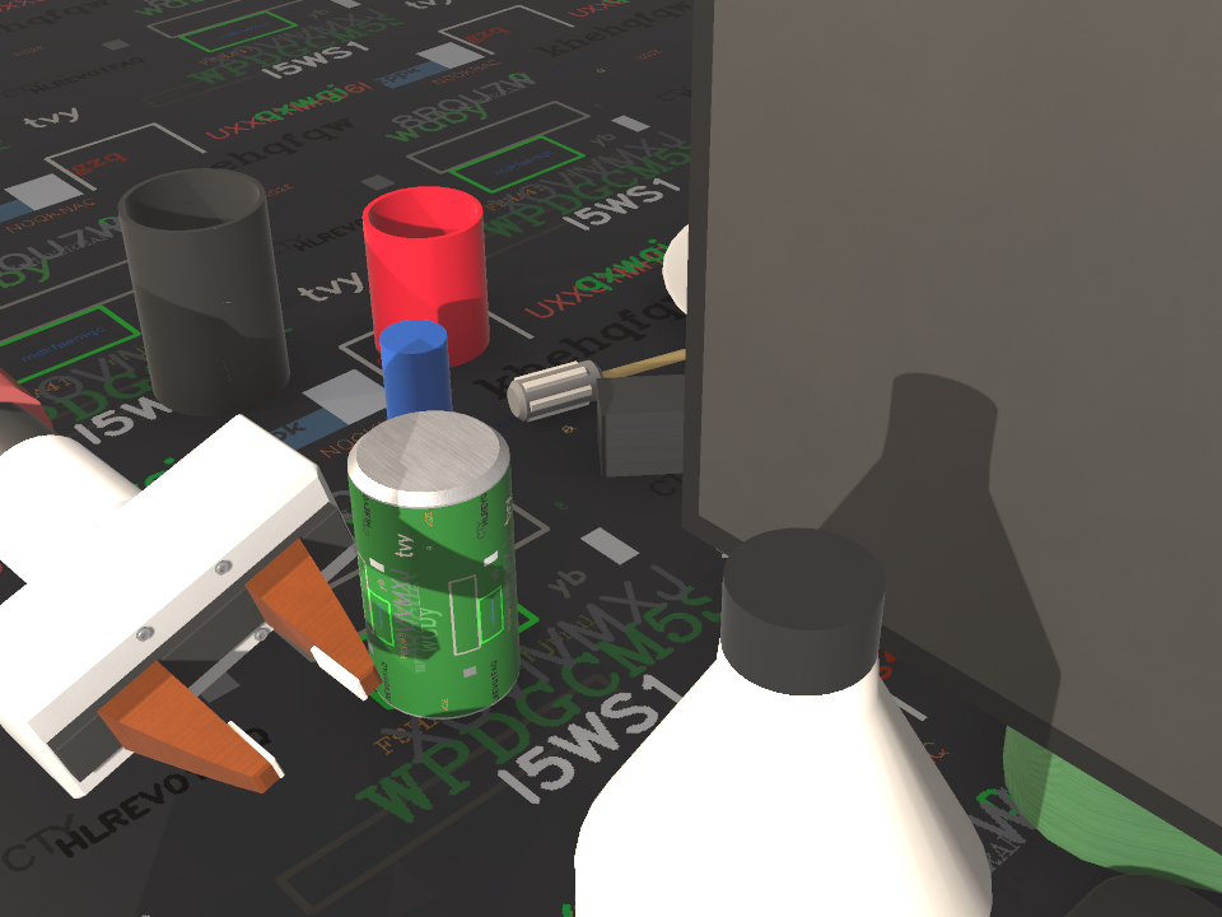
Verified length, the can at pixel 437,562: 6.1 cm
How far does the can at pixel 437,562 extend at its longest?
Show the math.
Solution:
True size = 6.1 cm (given)
There's nothing to calculate: the length is 6.1 cm.
